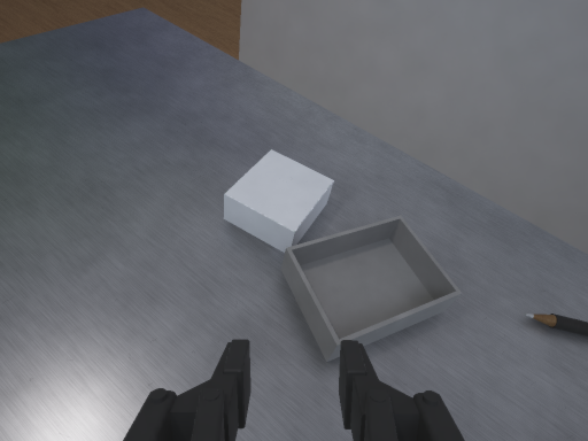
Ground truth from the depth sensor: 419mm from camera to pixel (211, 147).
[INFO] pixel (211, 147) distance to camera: 419mm
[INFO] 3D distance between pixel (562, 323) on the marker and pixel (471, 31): 456mm
